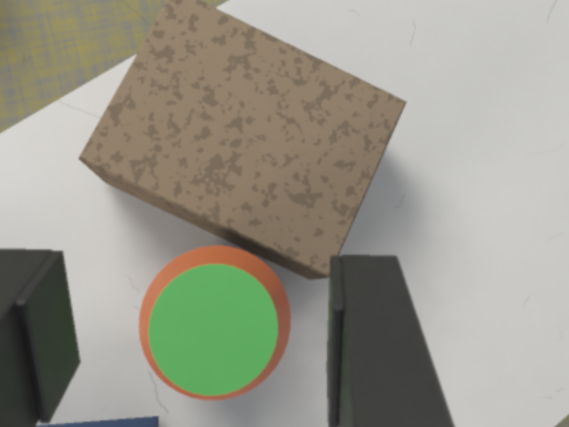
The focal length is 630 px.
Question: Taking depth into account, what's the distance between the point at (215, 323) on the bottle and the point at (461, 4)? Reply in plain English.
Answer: I'd say 20.8 cm.

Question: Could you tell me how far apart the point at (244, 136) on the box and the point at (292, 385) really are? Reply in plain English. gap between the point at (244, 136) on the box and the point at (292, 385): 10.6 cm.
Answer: Straight line: 10.6 cm.

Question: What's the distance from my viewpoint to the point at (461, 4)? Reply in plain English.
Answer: It's 28.5 cm away.

